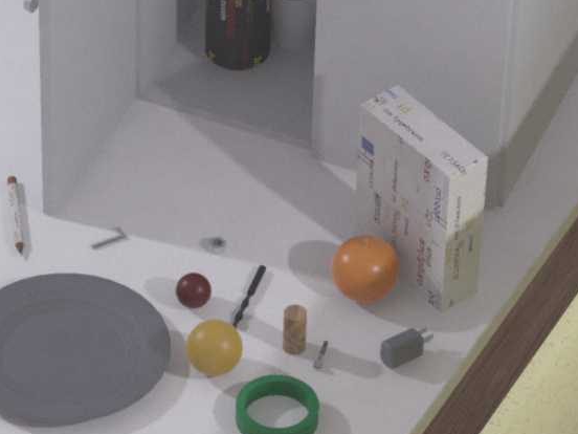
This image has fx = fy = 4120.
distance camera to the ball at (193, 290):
15.9 ft
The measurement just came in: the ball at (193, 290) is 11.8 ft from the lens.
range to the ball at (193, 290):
11.8 ft
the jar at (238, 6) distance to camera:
12.4 ft
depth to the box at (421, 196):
11.7 ft
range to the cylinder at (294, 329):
11.7 ft
